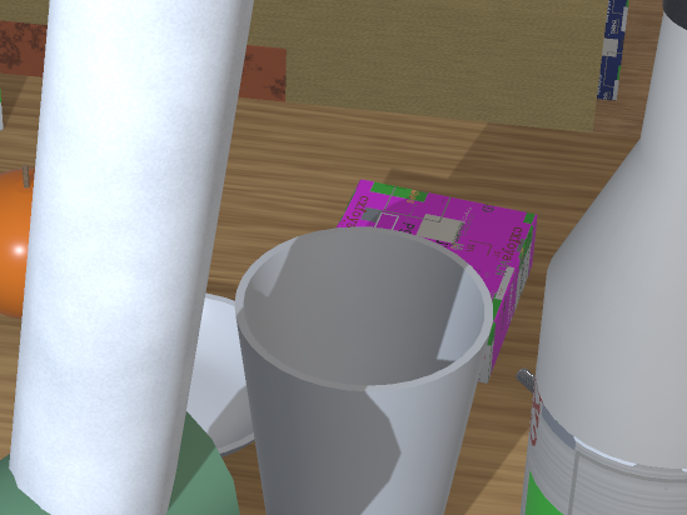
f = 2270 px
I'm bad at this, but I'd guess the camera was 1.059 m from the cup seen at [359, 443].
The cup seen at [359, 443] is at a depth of 0.766 m.
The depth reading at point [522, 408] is 0.909 m.
